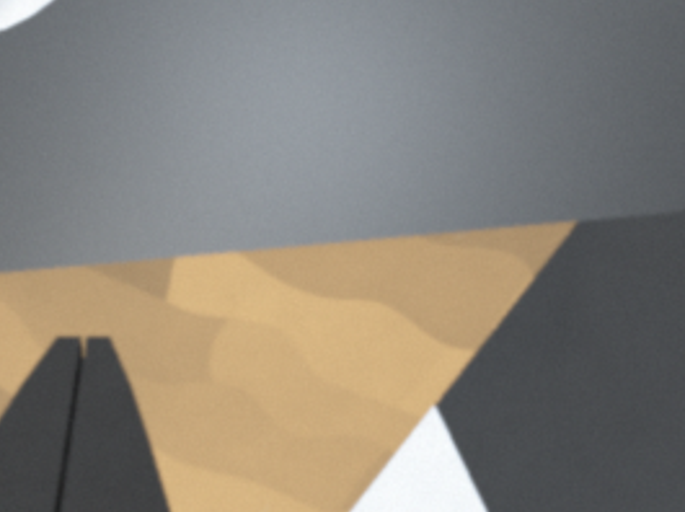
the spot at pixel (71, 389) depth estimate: 9.7 cm
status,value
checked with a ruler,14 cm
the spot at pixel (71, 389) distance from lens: 14 cm
